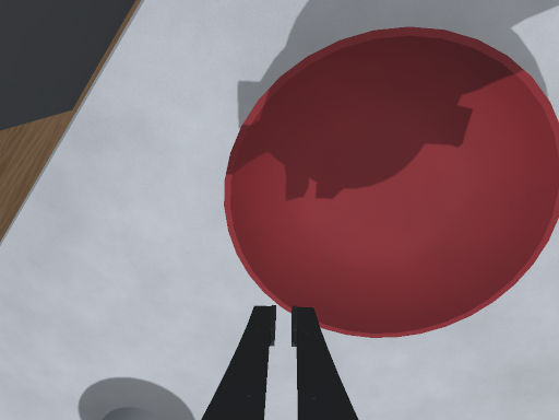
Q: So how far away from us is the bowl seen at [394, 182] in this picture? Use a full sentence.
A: The range from the camera to the bowl seen at [394, 182] is 19 cm.
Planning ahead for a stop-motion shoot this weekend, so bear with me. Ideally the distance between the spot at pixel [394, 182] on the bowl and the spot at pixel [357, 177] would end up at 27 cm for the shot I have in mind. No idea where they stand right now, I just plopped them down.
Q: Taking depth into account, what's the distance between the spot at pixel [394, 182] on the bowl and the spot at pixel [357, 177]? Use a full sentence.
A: Taking depth into account, the spot at pixel [394, 182] on the bowl and the spot at pixel [357, 177] are 2 cm apart.
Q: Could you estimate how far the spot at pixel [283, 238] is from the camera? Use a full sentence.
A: The range from the camera to the spot at pixel [283, 238] is 20 cm.
